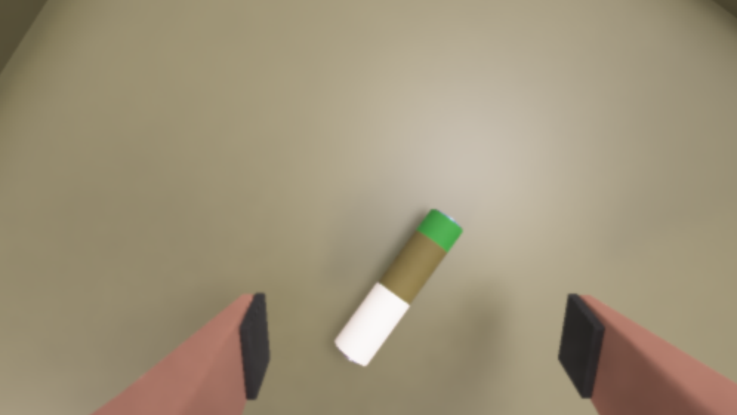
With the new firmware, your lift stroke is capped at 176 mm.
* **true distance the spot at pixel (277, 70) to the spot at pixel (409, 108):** 37 mm
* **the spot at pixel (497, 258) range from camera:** 136 mm
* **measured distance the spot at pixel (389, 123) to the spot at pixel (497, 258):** 48 mm
